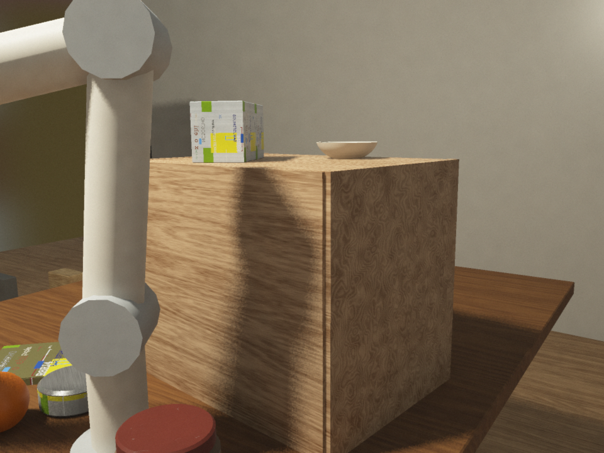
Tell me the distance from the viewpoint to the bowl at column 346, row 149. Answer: ~713 mm.
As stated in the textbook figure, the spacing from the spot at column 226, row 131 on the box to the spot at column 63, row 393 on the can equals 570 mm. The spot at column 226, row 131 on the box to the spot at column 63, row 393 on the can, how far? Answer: 570 mm.
